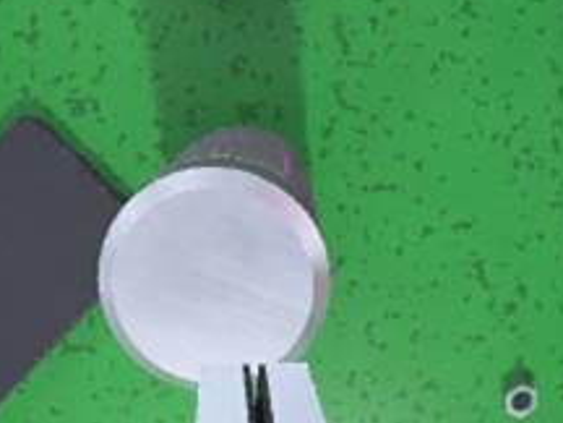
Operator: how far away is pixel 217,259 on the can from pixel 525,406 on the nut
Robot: approximately 19.6 centimetres
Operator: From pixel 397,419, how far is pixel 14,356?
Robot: approximately 15.6 centimetres
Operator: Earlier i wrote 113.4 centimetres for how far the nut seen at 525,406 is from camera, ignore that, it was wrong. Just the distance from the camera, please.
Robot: approximately 32.9 centimetres
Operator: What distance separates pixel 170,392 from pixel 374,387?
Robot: approximately 8.1 centimetres
